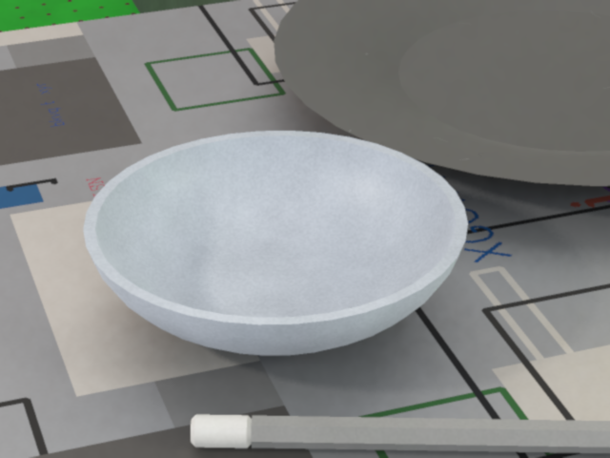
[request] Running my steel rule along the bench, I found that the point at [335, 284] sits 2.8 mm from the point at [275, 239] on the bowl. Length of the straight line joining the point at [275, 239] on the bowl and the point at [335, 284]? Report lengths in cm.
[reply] About 2.8 centimetres, going by the photo. Is 2.8 mm a typo?
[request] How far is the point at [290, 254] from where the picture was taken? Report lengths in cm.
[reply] 44.6 centimetres
